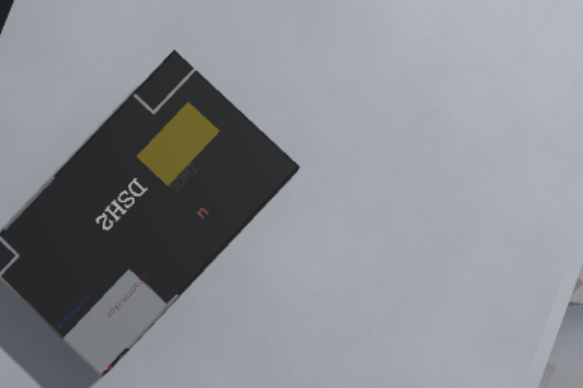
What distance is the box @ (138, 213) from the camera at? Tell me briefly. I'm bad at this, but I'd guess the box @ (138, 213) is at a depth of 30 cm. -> Approximately 32.4 cm.
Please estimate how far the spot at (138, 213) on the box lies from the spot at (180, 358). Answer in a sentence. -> It comes to 4.9 cm.
